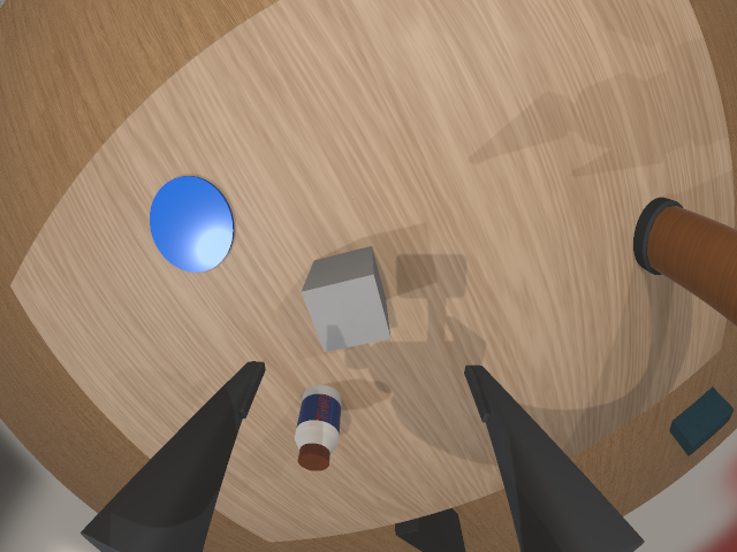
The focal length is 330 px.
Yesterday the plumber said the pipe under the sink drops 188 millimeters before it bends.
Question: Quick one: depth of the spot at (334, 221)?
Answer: 278 millimeters

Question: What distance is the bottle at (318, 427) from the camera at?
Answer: 291 millimeters

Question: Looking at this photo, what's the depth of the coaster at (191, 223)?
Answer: 272 millimeters

